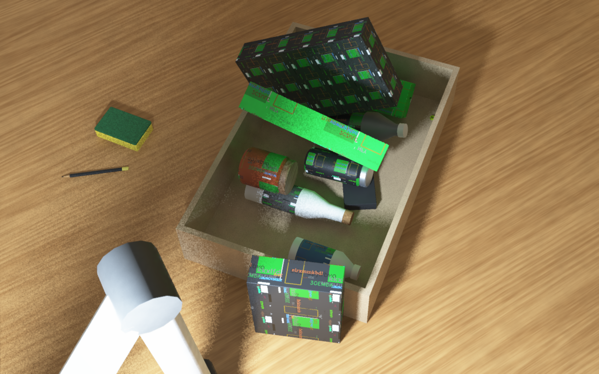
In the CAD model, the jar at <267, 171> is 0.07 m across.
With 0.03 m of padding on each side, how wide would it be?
That comes to 0.13 m.
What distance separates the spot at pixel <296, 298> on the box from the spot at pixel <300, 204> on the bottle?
0.27 m
